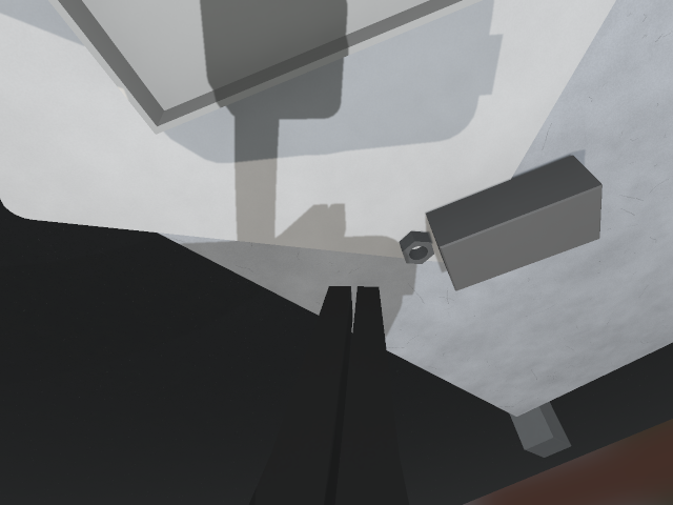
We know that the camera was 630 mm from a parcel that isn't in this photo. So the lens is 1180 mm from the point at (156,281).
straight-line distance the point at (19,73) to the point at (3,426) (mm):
1962
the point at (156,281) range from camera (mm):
1180
